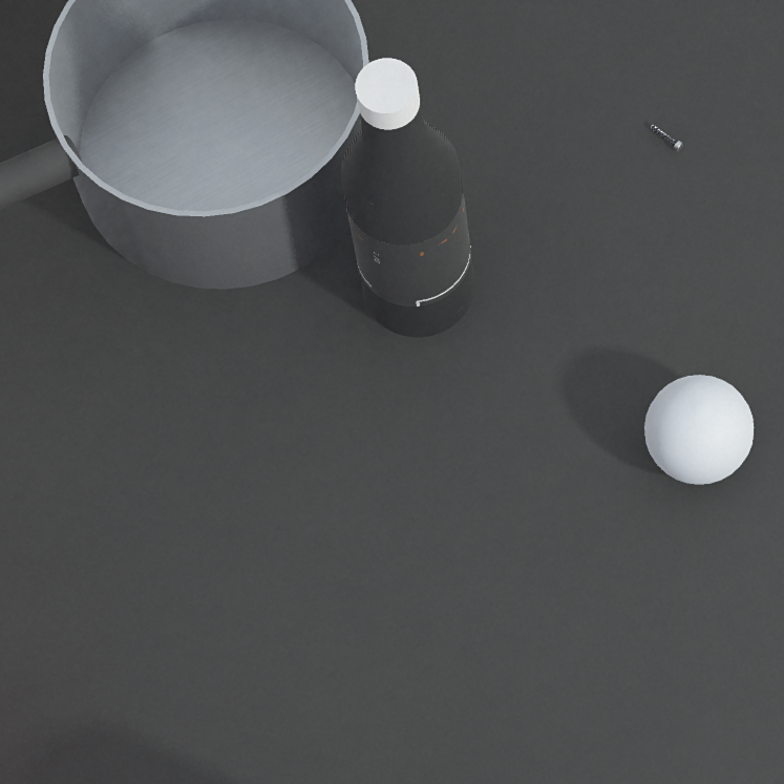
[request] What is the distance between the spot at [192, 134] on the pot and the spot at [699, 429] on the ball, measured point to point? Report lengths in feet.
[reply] They're about 1.1 feet apart.
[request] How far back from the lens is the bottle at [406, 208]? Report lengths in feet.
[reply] That's 6.4 feet.
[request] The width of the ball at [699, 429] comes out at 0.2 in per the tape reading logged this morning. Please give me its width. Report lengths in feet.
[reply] 0.2 in can't be right. It looks like about 0.2 feet.
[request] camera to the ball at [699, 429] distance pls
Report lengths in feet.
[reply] The camera is 6.6 feet from the ball at [699, 429].
